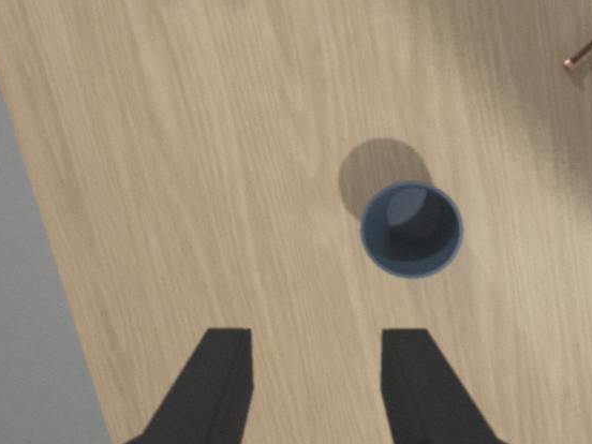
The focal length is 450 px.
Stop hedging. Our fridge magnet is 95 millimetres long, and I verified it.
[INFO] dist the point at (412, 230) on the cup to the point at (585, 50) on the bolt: 205 millimetres
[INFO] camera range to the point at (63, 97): 526 millimetres
